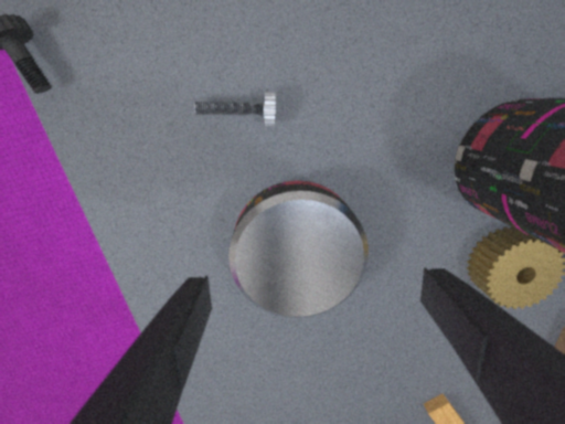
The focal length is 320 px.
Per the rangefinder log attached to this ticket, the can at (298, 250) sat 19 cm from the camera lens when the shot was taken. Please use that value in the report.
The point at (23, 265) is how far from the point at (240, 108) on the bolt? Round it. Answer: Taking depth into account, the point at (240, 108) on the bolt and the point at (23, 265) are 142 cm apart.
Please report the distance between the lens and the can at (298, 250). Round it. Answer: The z-distance from the camera to the can at (298, 250) is 19 cm.
